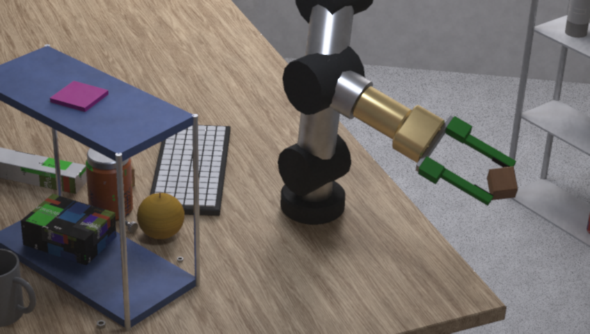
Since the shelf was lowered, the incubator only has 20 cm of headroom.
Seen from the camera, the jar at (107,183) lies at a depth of 212 cm.
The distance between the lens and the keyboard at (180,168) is 229 cm.
